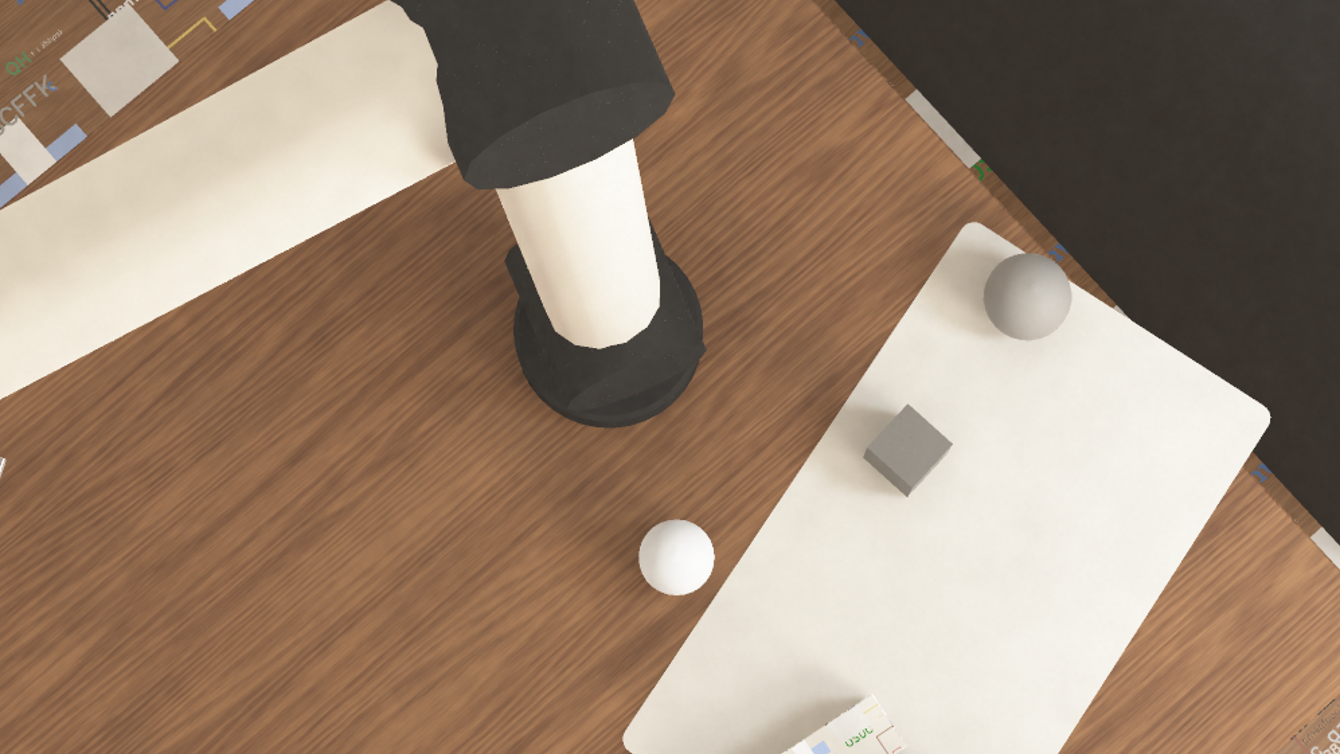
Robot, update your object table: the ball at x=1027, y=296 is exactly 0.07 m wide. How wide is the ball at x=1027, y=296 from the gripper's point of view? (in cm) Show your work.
Actual size = 7.0 cm, as given
There's nothing to calculate: the width is 7.0 cm.
